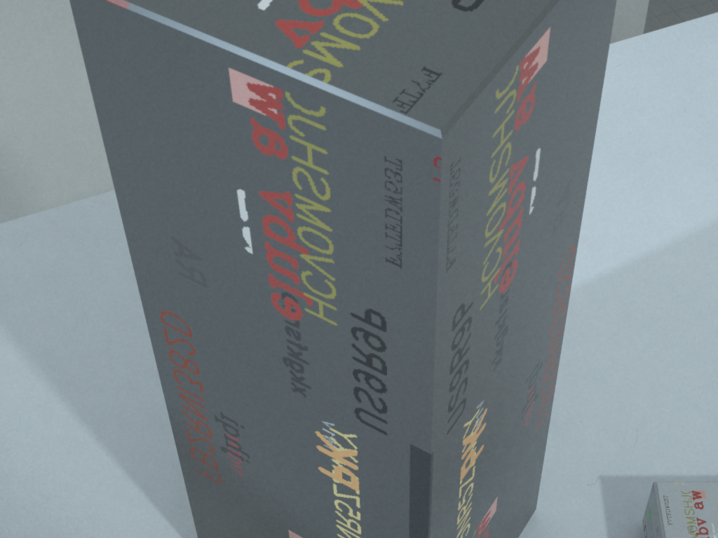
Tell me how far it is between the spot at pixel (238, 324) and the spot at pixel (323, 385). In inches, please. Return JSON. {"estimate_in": 0.9}
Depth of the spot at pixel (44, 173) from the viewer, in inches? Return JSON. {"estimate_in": 34.1}
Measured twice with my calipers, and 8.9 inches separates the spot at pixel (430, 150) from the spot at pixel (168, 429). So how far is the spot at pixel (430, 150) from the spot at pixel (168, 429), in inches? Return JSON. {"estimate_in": 8.9}
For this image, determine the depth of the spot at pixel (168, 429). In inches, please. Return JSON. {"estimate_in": 15.6}
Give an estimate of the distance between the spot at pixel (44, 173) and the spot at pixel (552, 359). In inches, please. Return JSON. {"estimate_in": 22.6}
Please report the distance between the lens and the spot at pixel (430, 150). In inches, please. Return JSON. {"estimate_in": 7.5}
